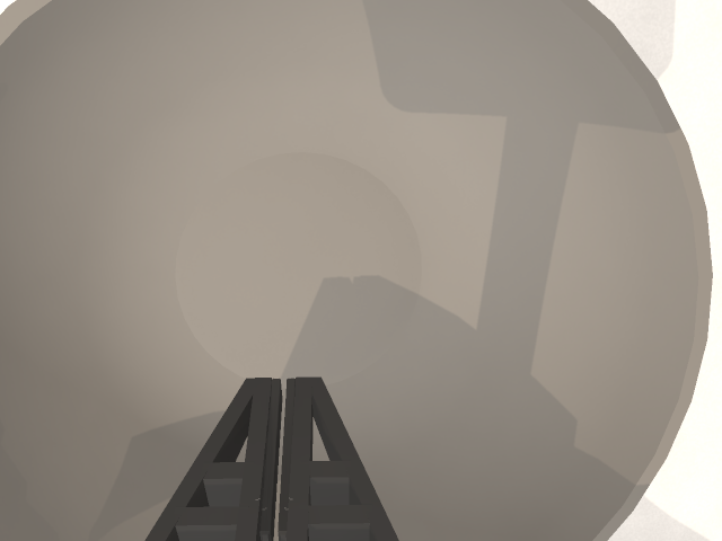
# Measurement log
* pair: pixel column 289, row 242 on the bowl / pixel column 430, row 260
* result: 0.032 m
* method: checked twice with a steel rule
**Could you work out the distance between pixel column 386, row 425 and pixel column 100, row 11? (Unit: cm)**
10.7 cm

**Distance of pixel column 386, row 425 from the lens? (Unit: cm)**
17.1 cm

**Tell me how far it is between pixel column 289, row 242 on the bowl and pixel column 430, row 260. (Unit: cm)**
3.2 cm

